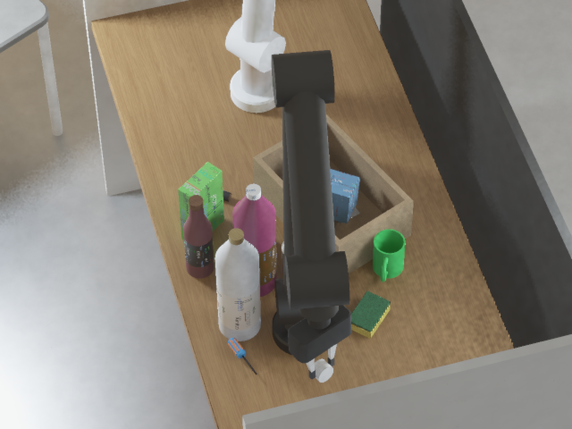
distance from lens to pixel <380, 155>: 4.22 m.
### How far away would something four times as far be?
16.88 m.

